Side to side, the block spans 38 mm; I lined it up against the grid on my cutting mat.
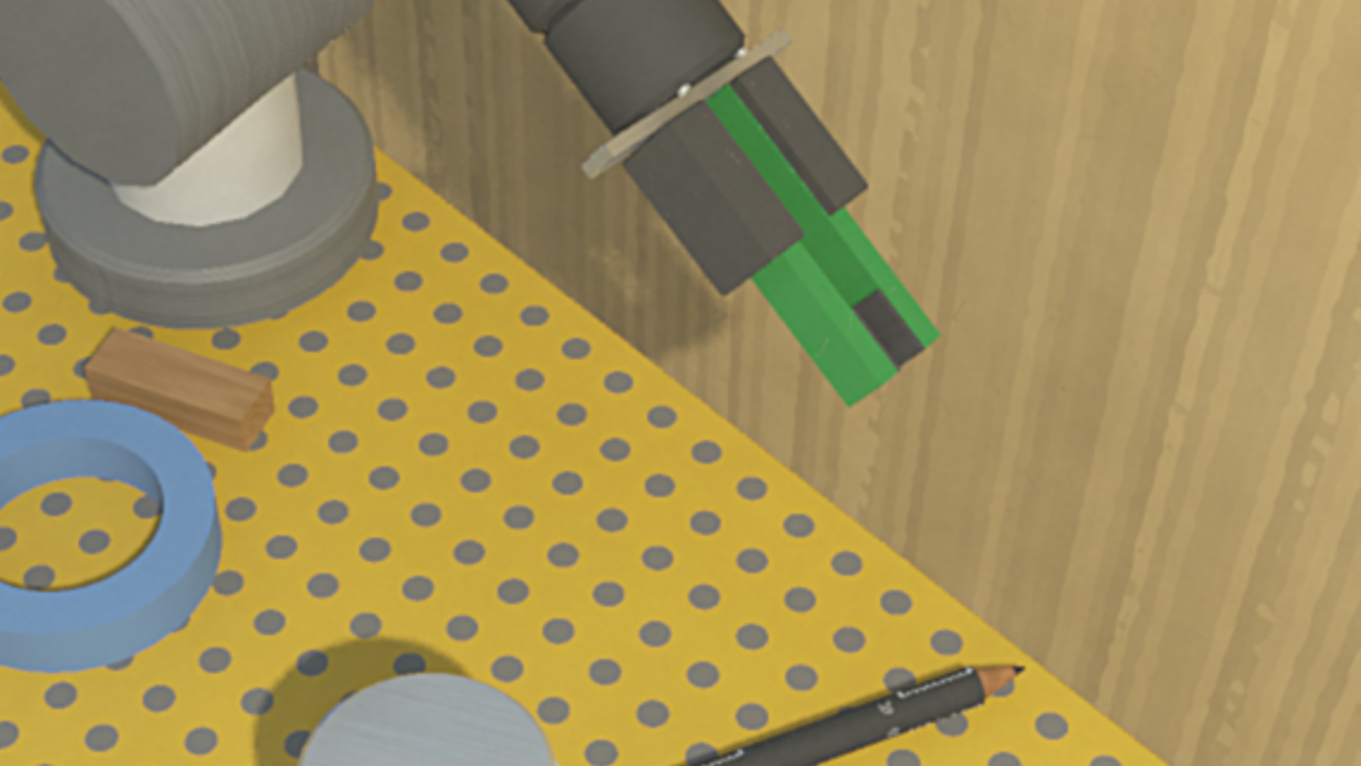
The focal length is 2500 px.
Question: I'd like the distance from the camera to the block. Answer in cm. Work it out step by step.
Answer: True span: about 3.8 cm (your figure)
Opposite edges: (168, 421), (191, 353)
Apparent span = sqrt((191 - 168)^2 + (421 - 353)^2) = 72 px
Depth = focal length * true span / apparent span = 2500 * 3.8 / 72 = 131.9 cm
